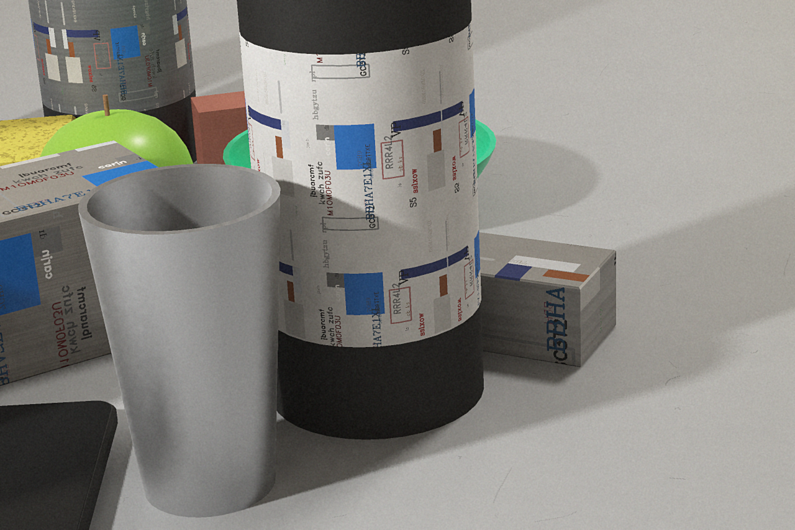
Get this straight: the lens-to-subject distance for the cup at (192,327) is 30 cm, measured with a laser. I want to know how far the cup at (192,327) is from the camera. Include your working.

Distance from the camera = 30.0 cm (from the question)
So the depth is 30.0 cm.
